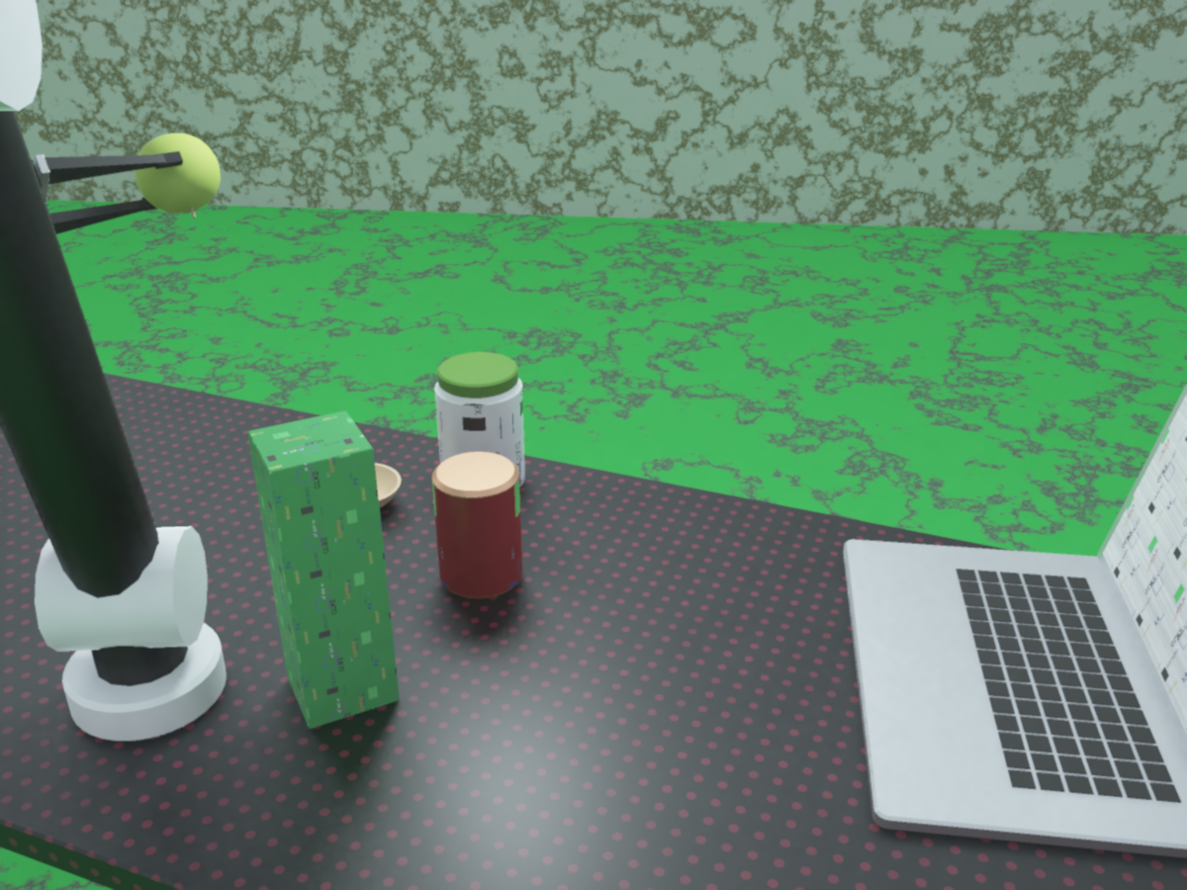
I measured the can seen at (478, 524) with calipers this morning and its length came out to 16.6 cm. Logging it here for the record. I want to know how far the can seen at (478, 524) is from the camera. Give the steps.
True size = 16.6 cm (given)
Edge pixels: (474, 452), (483, 597)
Size in pixels = √((483 - 474)² + (597 - 452)²) = 145 px
Focal length ≈ 1150 px
Depth = focal length · true size / size in pixels = 1150 · 16.6 / 145 = 131.7 cm
